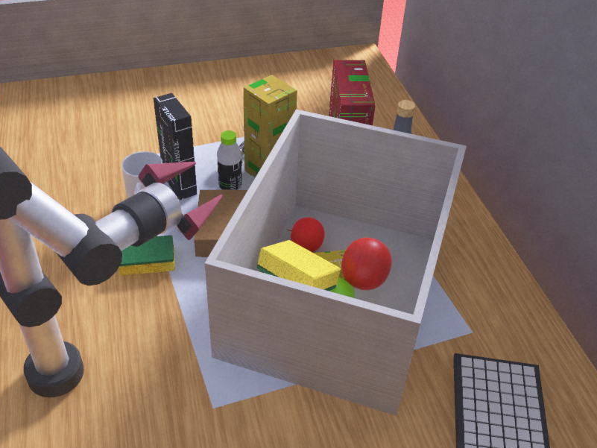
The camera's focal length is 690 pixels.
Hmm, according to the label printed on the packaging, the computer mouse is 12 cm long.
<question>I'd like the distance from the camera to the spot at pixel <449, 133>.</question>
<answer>169.2 cm</answer>
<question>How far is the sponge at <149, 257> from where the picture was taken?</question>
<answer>121.4 cm</answer>
